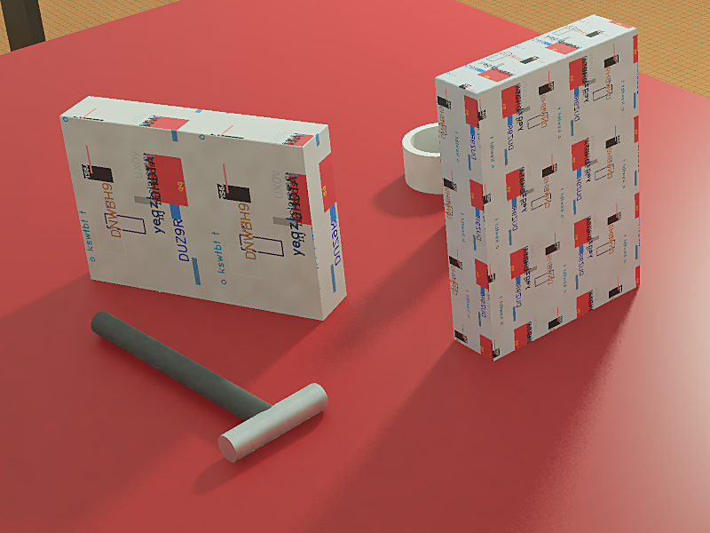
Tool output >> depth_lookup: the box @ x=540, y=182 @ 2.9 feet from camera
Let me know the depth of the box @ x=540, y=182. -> 2.9 feet.
